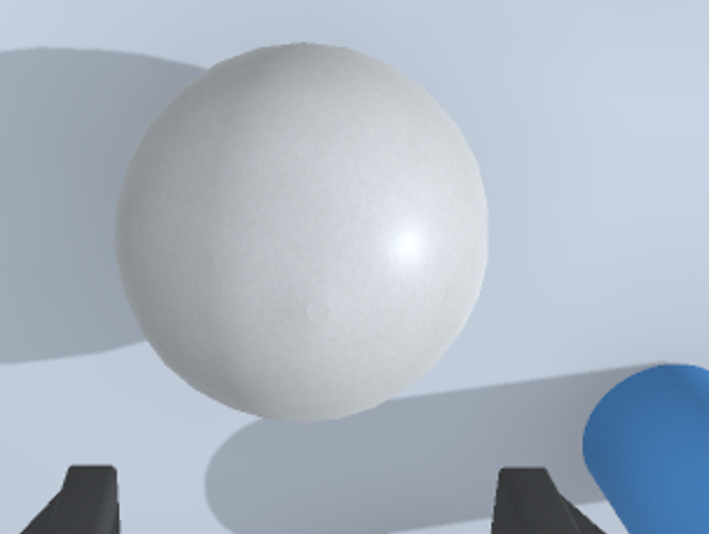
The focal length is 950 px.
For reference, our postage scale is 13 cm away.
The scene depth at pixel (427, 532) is 21.9 cm.
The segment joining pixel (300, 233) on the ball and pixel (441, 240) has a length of 2.1 cm.
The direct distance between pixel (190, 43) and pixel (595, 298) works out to 9.6 cm.
